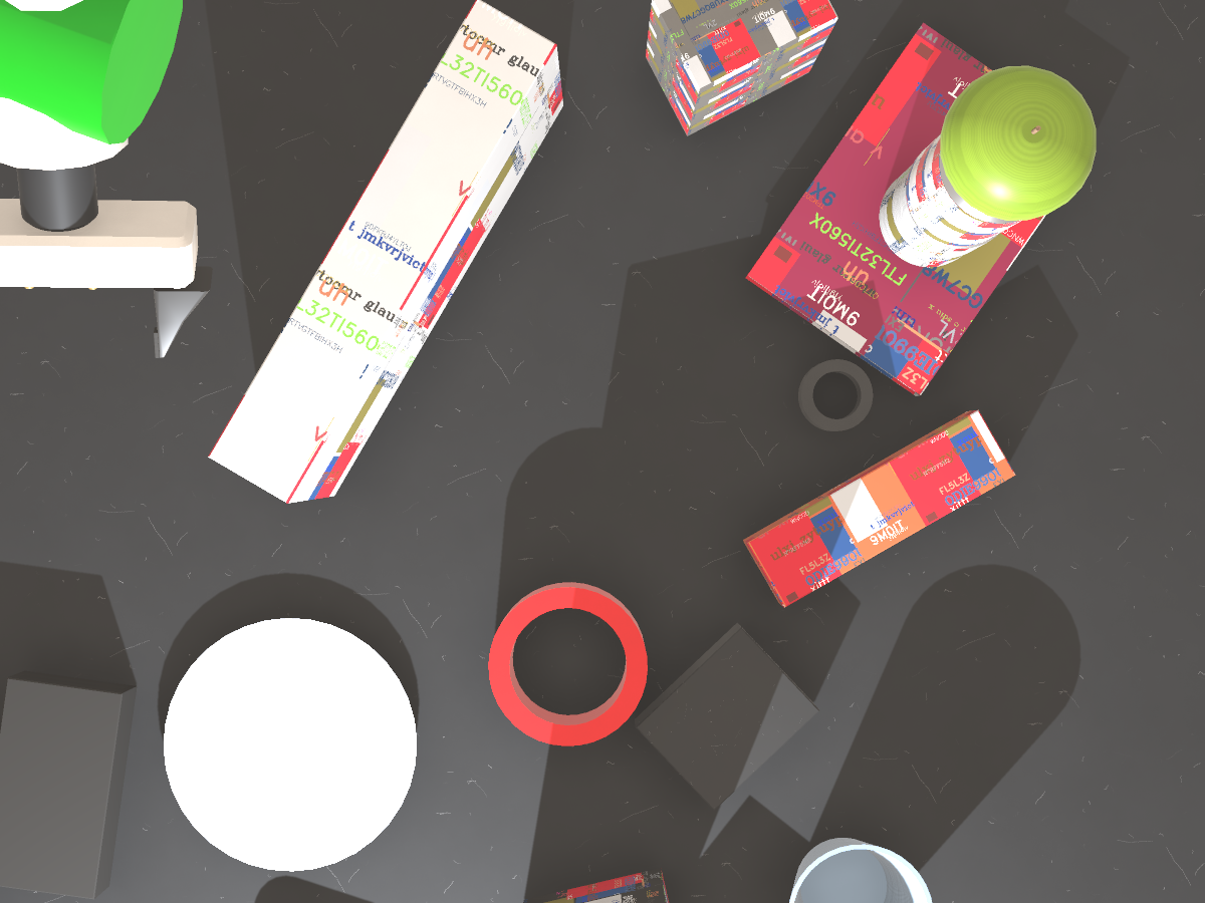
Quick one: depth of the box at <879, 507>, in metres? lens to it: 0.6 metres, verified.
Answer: 0.6 metres.
